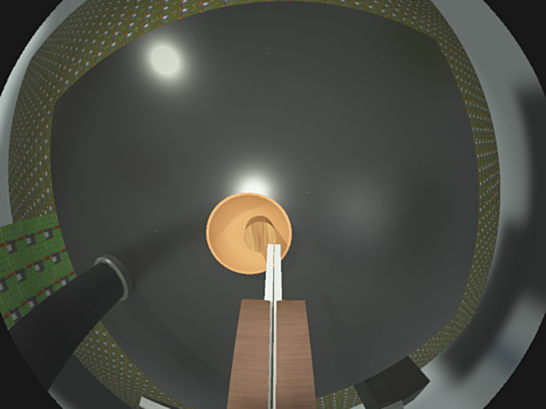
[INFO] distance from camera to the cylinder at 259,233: 7.9 inches
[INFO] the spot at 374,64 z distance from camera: 9.1 inches
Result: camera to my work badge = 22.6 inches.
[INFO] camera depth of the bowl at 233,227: 9.4 inches
